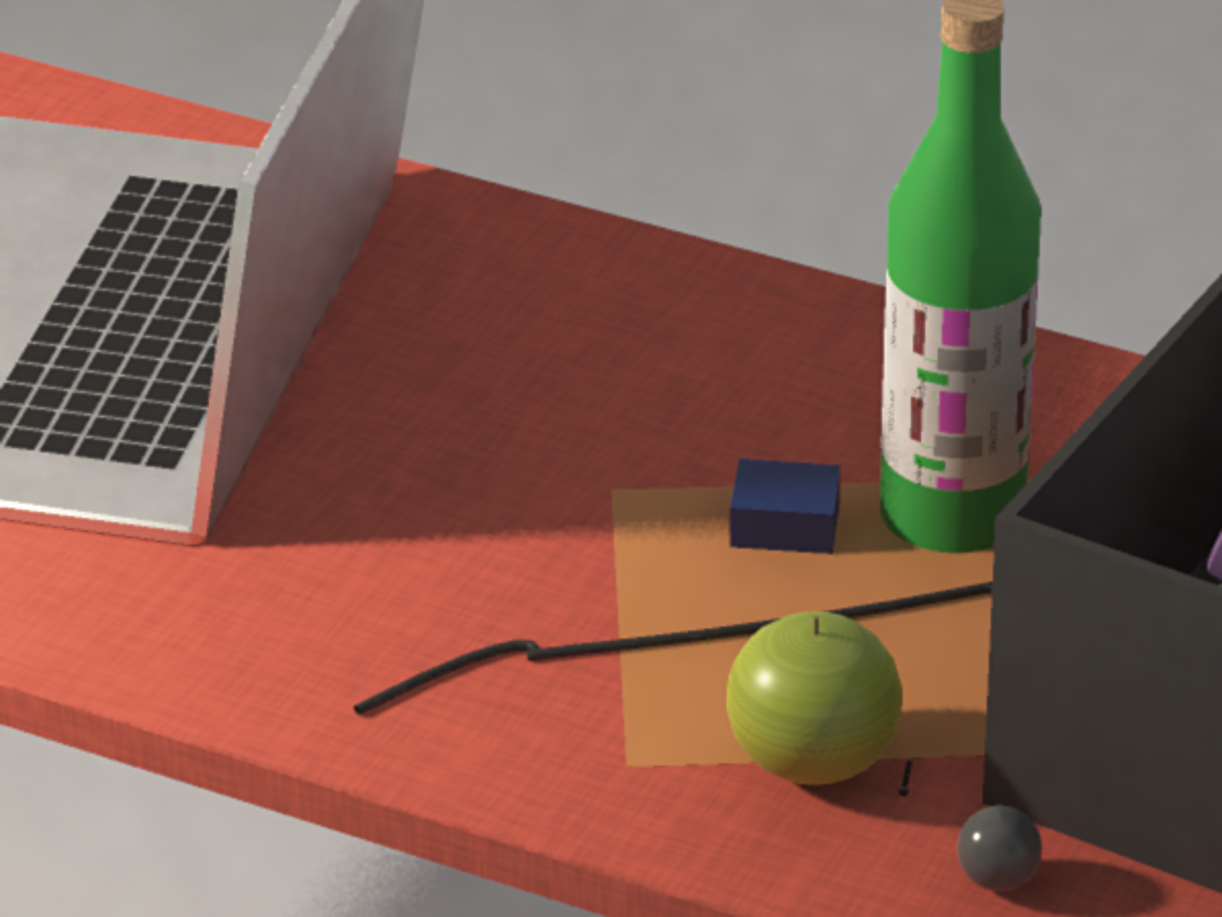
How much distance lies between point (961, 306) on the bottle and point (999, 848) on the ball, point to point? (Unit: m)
About 0.3 meters
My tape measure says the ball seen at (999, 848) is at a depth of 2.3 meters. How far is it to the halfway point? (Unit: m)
1.15 meters
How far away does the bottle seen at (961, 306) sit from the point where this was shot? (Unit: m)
About 2.45 meters
